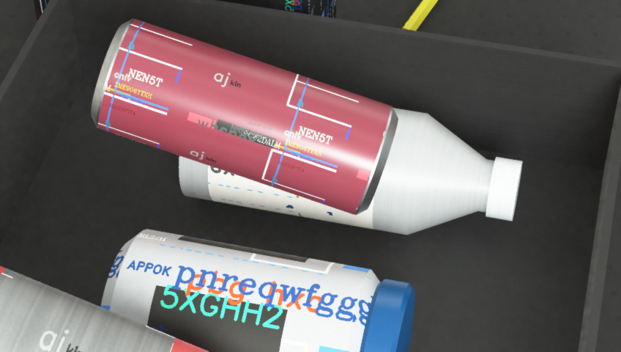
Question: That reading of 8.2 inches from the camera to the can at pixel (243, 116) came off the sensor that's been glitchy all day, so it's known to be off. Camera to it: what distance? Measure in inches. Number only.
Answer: 25.8

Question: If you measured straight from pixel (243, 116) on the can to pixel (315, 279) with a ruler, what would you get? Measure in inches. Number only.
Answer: 3.2

